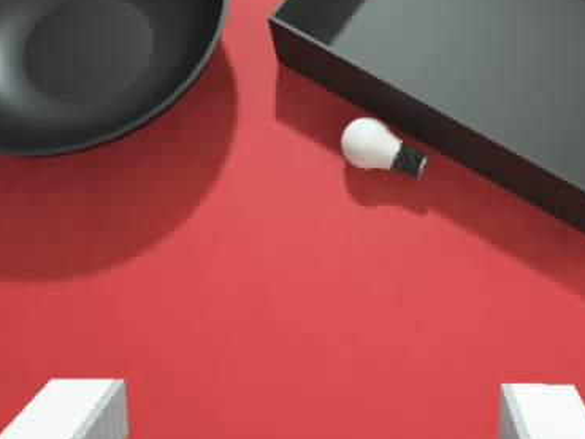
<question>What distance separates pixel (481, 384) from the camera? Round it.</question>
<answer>14 inches</answer>
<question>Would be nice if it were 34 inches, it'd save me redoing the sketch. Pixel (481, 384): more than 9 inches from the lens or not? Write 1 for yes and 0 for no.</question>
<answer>1</answer>
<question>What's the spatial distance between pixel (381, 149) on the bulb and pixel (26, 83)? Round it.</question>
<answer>9 inches</answer>
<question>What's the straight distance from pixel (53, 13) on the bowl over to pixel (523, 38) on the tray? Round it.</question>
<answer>12 inches</answer>
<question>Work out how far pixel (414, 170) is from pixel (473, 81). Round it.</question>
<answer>3 inches</answer>
